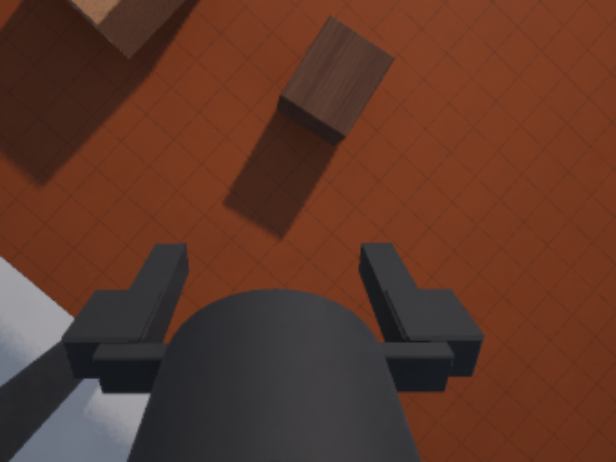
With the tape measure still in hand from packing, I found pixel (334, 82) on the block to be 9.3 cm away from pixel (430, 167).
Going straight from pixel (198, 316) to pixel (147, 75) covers 20.2 cm.
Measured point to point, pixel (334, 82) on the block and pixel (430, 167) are 9.3 cm apart.
